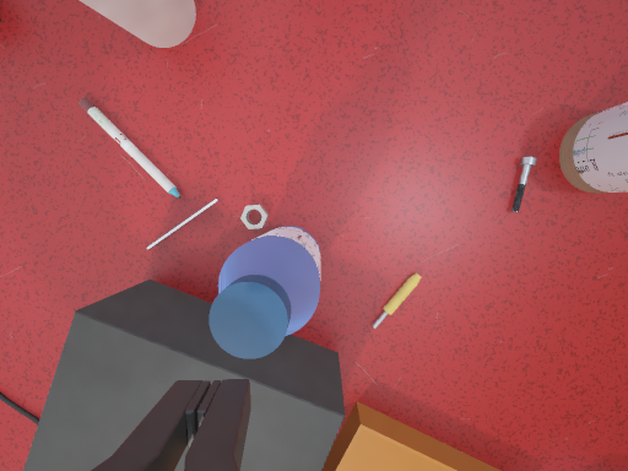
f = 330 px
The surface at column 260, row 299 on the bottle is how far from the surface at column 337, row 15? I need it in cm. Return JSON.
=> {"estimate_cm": 24.3}
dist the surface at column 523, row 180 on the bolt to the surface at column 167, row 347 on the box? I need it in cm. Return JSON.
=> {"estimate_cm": 28.3}
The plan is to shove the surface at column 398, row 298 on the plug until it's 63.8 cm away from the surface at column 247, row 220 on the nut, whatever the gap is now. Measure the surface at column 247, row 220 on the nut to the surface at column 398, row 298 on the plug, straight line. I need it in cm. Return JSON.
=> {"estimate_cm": 14}
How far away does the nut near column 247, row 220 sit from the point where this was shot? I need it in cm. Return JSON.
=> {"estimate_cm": 26.5}
